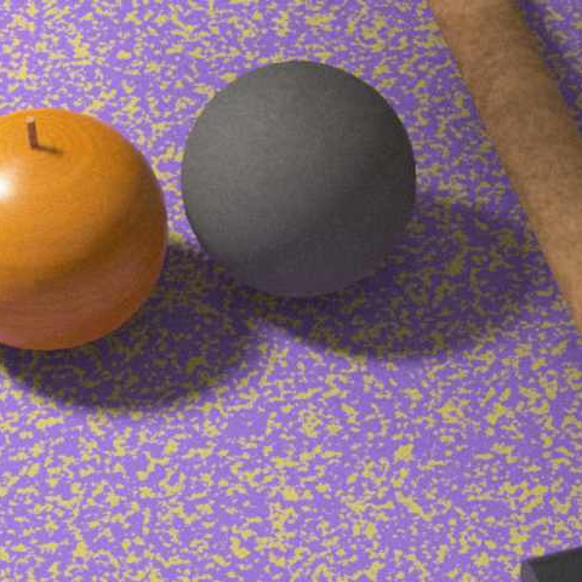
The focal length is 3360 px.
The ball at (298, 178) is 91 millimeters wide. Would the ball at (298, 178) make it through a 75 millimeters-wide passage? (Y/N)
N
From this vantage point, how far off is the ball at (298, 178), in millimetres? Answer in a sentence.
The camera is 1279 millimeters from the ball at (298, 178).
